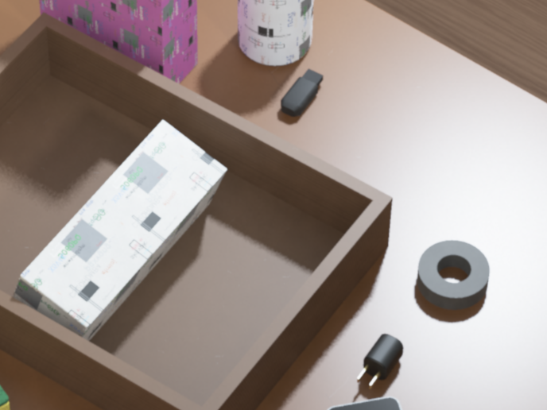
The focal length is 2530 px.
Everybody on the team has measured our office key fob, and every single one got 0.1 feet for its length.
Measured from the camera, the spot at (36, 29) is 8 feet away.
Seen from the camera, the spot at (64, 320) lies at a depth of 7.4 feet.
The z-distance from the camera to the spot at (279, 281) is 7.7 feet.
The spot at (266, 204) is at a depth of 7.9 feet.
